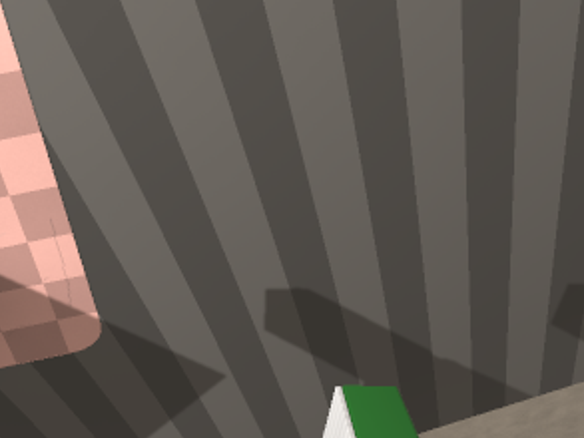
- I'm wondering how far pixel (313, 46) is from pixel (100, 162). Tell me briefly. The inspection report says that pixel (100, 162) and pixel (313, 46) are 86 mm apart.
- Straight line: 86 mm.
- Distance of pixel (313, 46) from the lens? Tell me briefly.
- Depth: 228 mm.
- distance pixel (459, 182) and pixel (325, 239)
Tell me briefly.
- Straight line: 61 mm.
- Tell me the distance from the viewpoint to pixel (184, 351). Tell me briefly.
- 325 mm from the camera.
